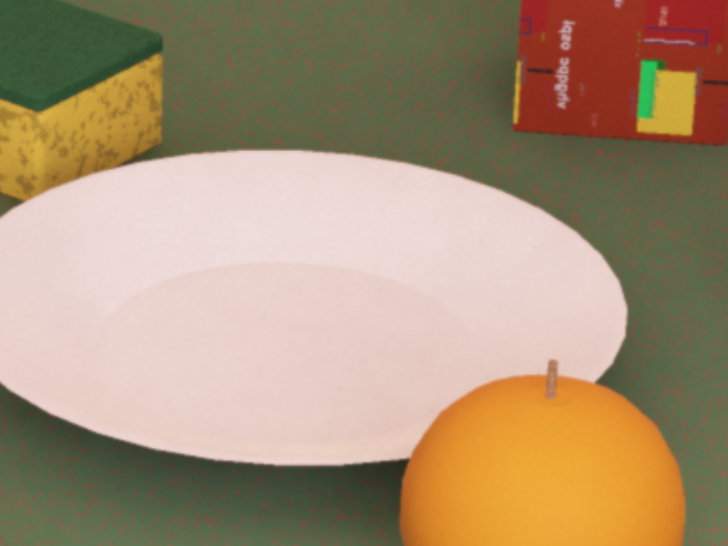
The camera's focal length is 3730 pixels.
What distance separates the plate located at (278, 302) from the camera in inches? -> 44.2
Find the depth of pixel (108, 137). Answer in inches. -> 47.1
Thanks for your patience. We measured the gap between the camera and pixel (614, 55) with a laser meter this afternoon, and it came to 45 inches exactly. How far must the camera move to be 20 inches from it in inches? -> 25
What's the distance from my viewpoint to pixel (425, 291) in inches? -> 41.4
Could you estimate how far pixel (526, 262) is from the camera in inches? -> 41.2
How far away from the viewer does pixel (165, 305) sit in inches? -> 40.9
